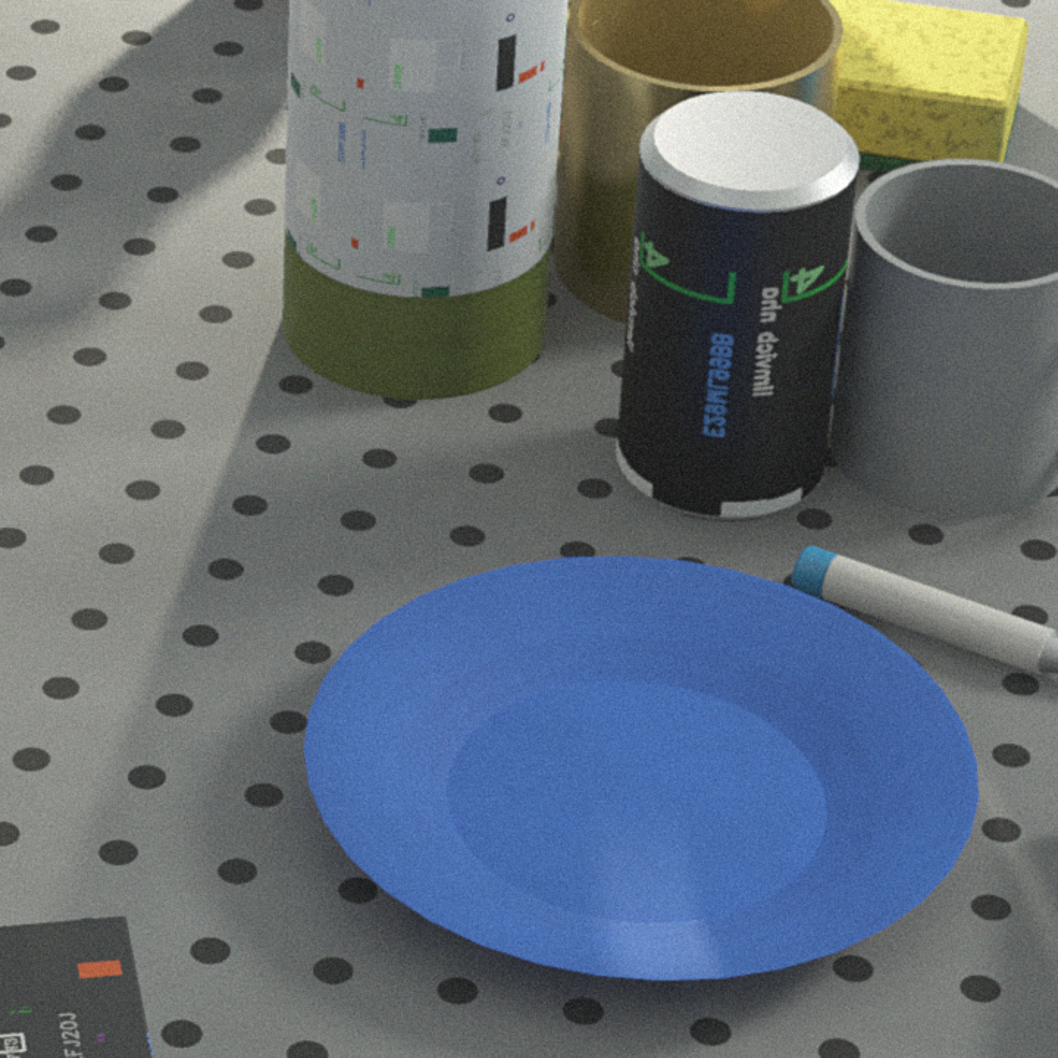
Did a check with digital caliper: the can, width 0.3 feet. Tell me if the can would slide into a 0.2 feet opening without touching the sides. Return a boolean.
false
